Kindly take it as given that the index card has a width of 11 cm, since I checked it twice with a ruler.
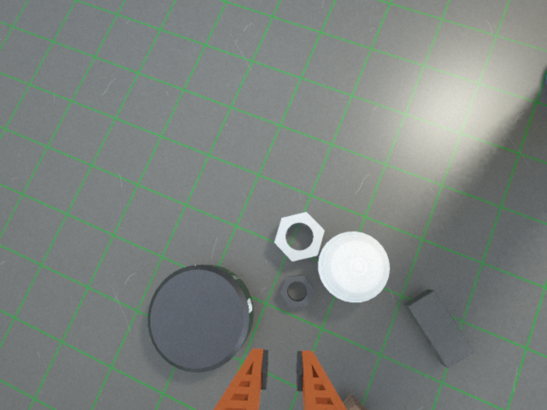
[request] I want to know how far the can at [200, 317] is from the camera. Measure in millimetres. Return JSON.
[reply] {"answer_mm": 282}
